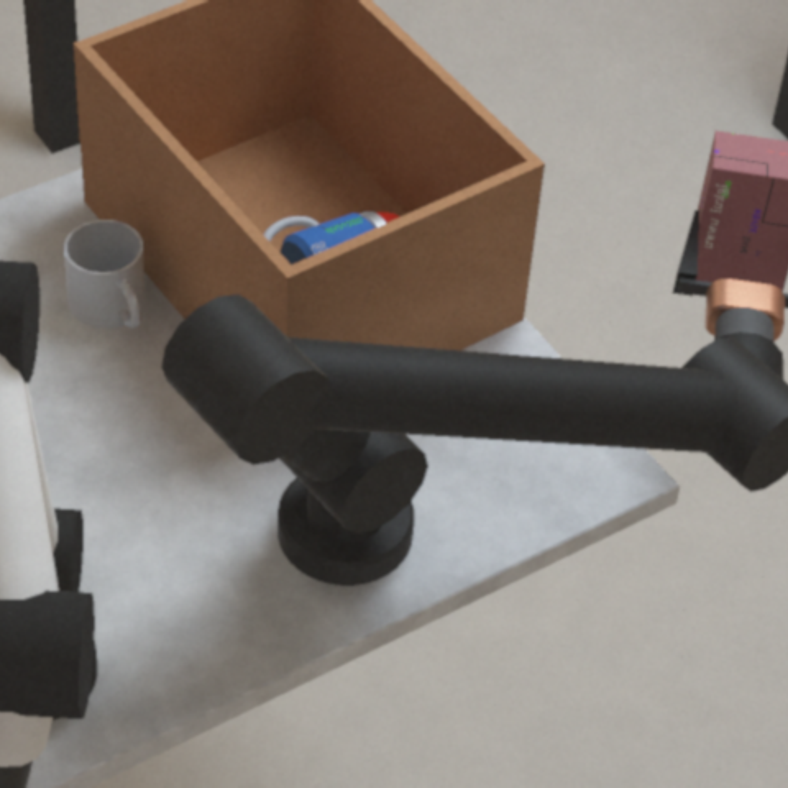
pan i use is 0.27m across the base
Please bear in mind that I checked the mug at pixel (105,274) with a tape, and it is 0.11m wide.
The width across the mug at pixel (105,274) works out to 0.11m.
